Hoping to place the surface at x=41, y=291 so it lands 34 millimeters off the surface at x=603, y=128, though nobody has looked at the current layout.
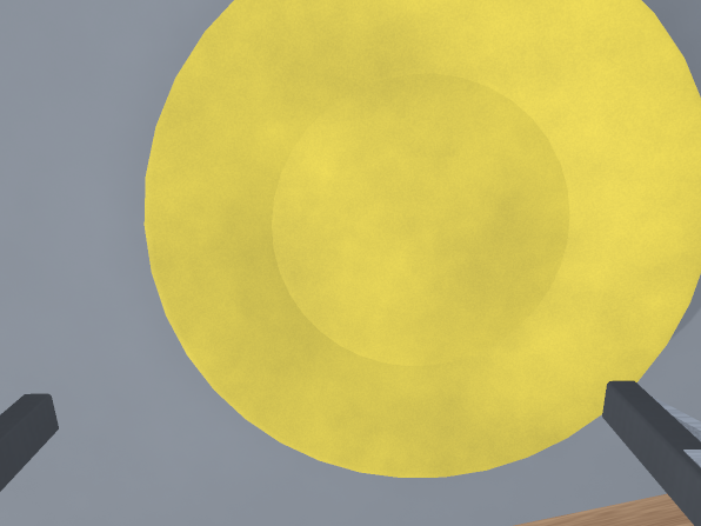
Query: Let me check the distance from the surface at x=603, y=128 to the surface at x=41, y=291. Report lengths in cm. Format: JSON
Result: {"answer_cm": 25.9}
